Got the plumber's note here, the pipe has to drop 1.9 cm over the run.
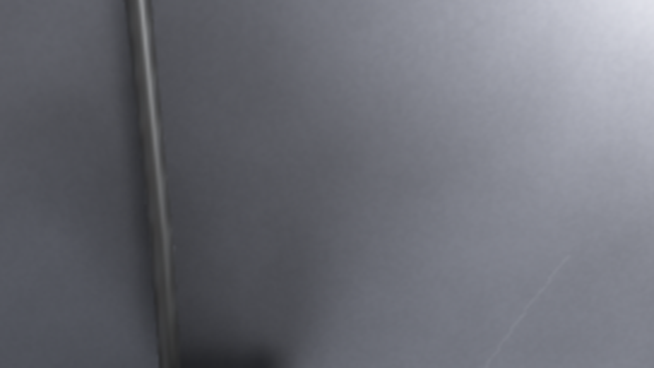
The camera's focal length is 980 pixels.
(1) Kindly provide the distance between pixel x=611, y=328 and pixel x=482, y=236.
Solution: 2.7 cm
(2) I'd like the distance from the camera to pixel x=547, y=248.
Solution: 14.7 cm
